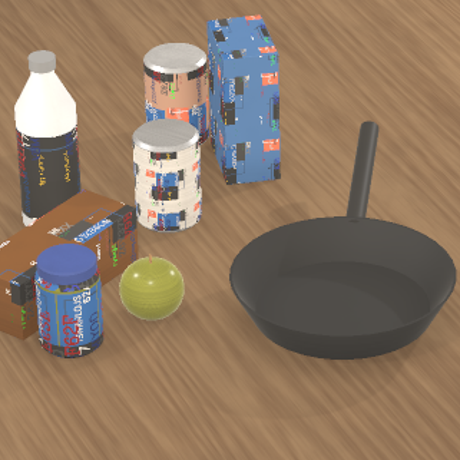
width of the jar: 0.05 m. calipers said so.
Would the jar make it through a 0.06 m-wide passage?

yes

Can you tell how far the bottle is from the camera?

2.31 m

